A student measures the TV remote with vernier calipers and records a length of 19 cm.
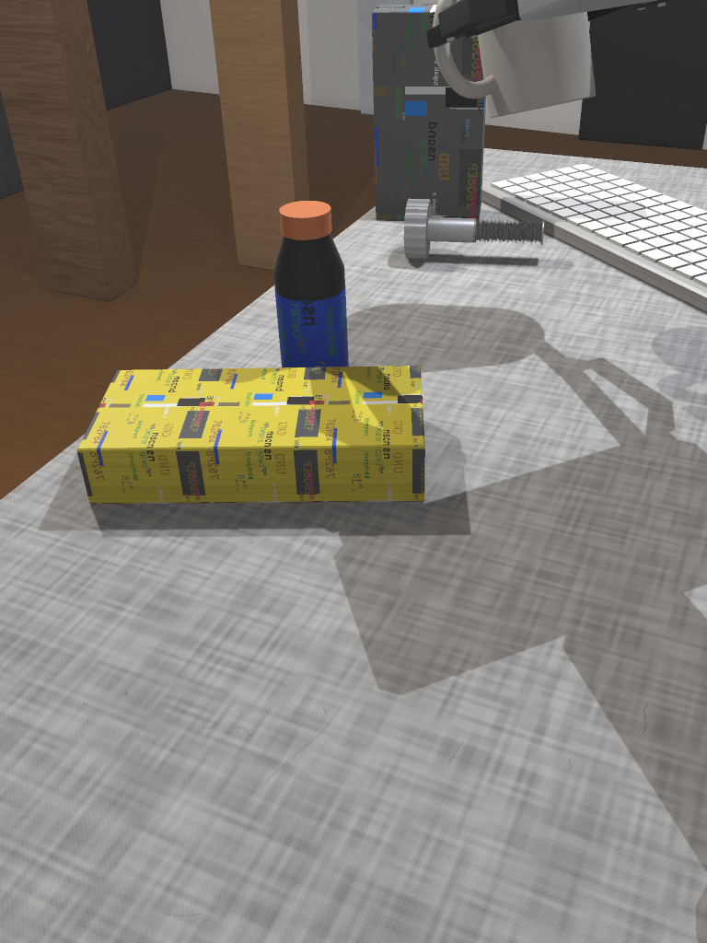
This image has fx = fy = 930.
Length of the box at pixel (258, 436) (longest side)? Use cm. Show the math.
Depth ≈ 49.2 cm
Opposite edges: (84, 436), (423, 433)
Size in the image = √((423 - 84)² + (436 - 433)²) = 339 px
Physical size = depth · size in the image / focal length = 49.2 · 339 / 930 = 17.9 cm
